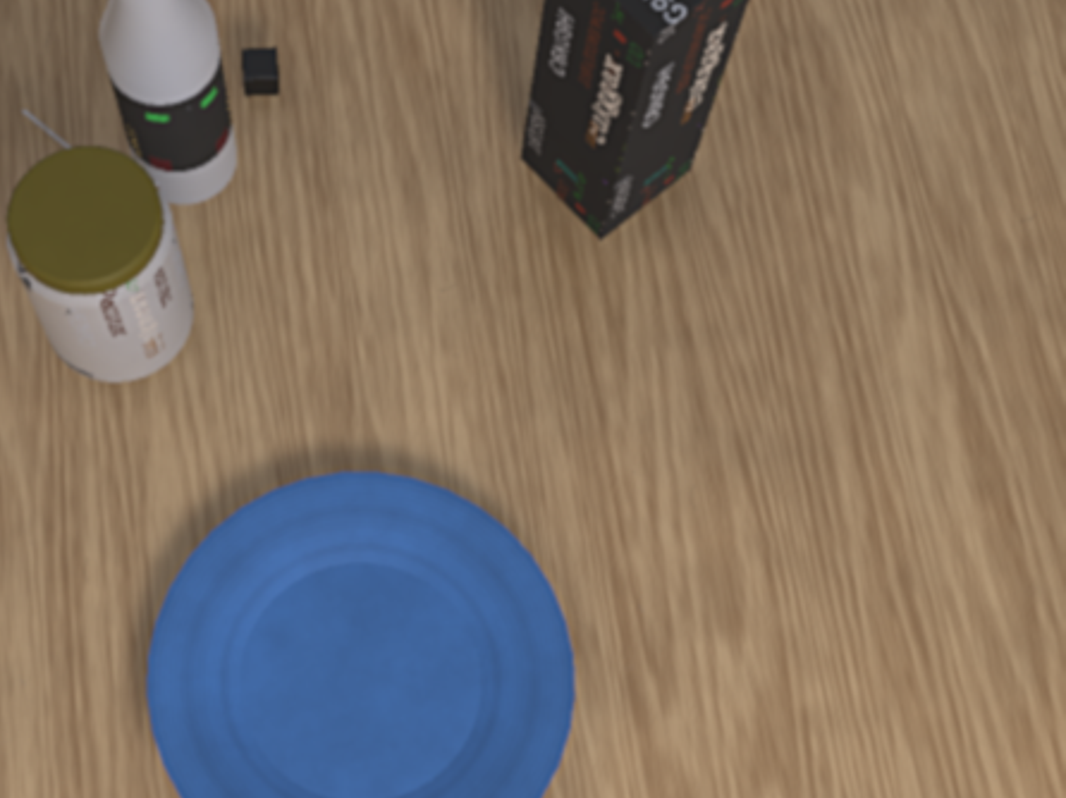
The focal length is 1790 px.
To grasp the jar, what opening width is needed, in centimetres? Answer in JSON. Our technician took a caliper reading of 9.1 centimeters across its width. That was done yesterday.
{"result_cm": 9.1}
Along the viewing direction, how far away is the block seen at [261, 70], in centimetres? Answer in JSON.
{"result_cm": 117.2}
